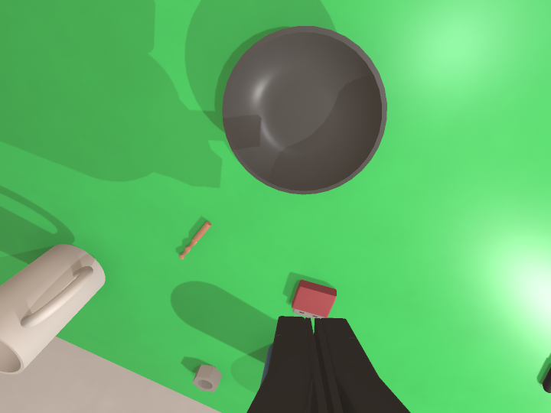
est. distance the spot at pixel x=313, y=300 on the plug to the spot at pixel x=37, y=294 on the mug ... 10.3 inches
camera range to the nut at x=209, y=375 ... 15.1 inches
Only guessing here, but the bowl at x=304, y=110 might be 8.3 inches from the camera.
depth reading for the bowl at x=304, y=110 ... 8.2 inches
